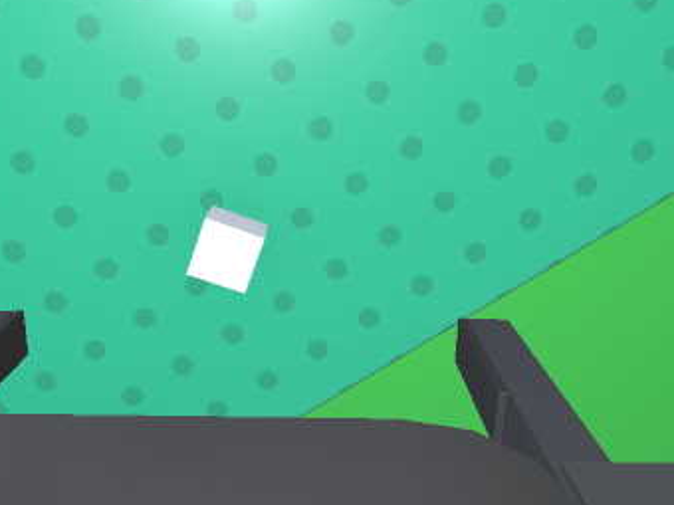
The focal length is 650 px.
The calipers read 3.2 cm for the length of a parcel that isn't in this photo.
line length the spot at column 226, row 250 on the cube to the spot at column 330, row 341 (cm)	6.4
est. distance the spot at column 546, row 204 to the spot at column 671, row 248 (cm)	86.6
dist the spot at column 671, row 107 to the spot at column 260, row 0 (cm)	16.1
